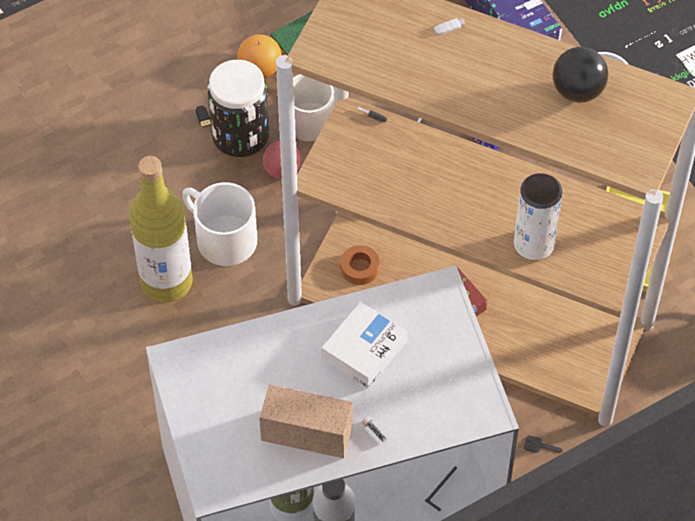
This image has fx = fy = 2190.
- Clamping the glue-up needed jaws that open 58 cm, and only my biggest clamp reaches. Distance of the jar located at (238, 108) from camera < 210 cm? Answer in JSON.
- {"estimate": false}
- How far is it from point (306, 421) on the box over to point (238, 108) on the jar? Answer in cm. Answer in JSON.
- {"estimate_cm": 67}
